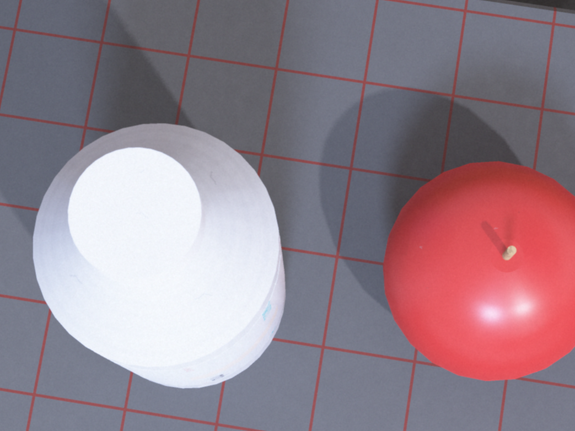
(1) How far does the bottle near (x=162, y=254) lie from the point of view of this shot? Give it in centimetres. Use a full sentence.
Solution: In camera coordinates, the bottle near (x=162, y=254) has a depth of 31.1 centimeters.
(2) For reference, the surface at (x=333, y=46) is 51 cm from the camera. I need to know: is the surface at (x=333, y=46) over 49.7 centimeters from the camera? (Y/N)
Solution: Y
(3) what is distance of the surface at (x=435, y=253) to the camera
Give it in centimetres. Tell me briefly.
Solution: The surface at (x=435, y=253) sits 43.4 centimeters from the camera.
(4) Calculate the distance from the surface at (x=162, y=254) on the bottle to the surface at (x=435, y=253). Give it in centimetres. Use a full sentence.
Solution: The straight-line distance between the surface at (x=162, y=254) on the bottle and the surface at (x=435, y=253) is 12.2 centimeters.
